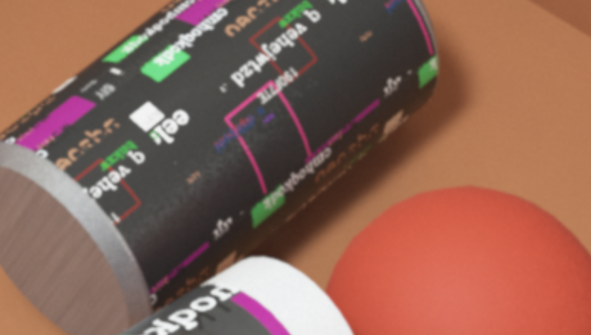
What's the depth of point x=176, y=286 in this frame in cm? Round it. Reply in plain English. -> Point x=176, y=286 sits about 79 centimetres away.
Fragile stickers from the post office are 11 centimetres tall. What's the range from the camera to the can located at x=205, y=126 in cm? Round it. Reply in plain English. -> I'd say 79 centimetres.
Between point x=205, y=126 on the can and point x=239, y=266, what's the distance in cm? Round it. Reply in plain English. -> About 6 centimetres apart.
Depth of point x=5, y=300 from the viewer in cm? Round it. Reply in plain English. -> Maybe 83 centimetres.
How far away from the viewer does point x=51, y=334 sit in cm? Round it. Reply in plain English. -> 82 centimetres, roughly.
